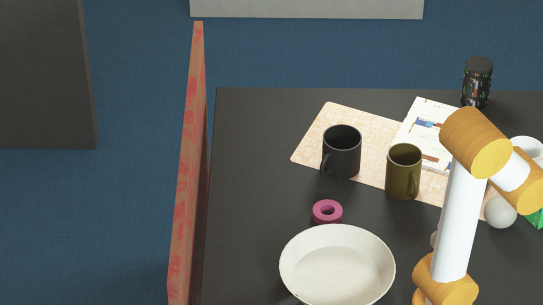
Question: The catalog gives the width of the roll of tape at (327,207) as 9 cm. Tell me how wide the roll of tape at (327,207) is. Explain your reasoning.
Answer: Physical size = 9.0 cm (from the question)
Answer: 9.0 cm
